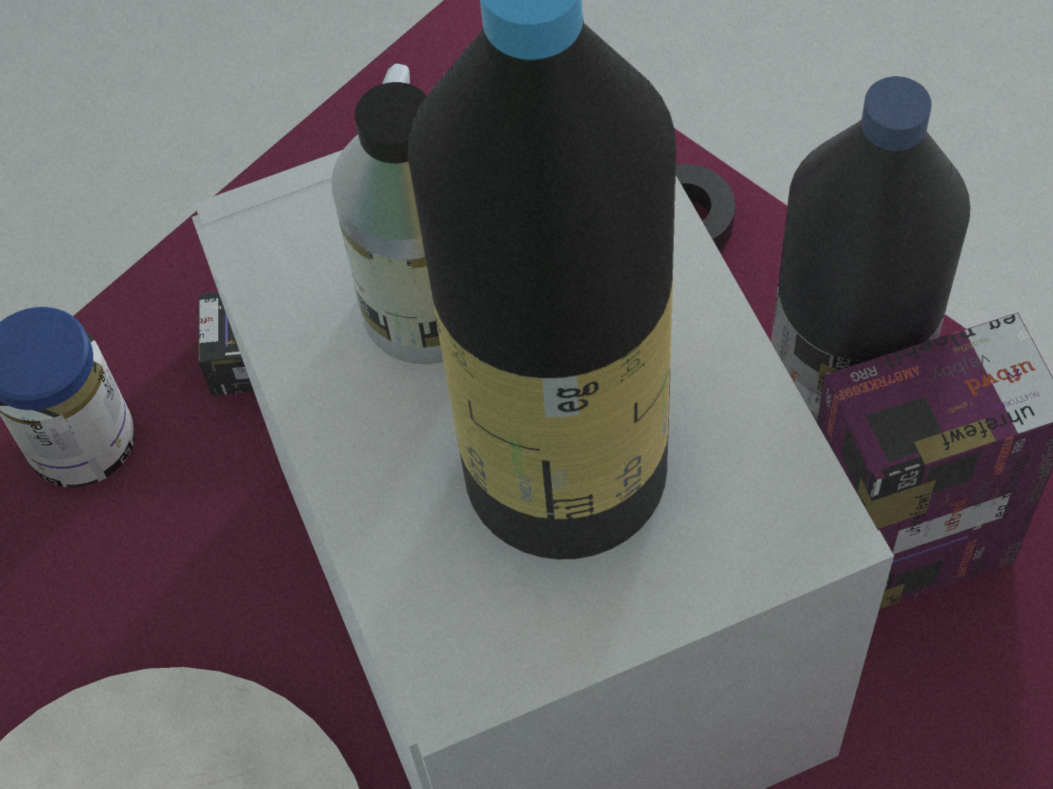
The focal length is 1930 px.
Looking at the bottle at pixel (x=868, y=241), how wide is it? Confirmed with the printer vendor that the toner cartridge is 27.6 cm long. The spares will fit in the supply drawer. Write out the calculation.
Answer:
Distance ≈ 93.2 cm
Opposite edges: (784, 240), (958, 261)
Span in pixels = sqrt((958 - 784)^2 + (261 - 240)^2) = 175 px
True span = distance * span in pixels / focal length = 93.2 * 175 / 1930 = 8.5 cm
